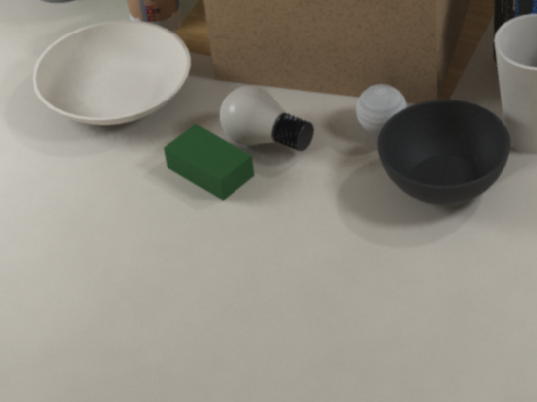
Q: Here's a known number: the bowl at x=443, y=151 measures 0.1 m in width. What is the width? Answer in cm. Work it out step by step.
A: Real size = 10.0 cm (your figure)
Answer: 10.0 cm
